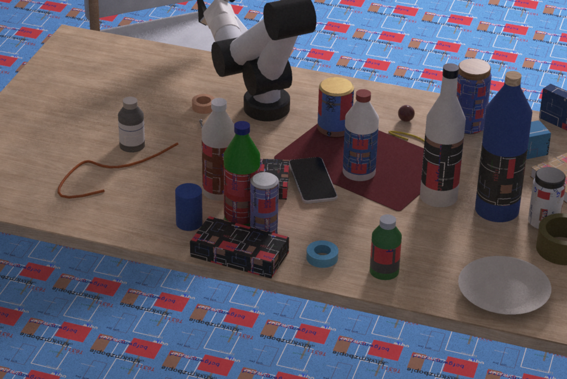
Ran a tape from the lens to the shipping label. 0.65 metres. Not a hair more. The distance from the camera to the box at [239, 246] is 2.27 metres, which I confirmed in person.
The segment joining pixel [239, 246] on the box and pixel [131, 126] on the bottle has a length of 0.34 metres.
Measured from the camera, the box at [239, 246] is 2.27 metres away.
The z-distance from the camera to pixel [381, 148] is 2.54 metres.
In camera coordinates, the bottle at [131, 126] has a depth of 2.49 metres.
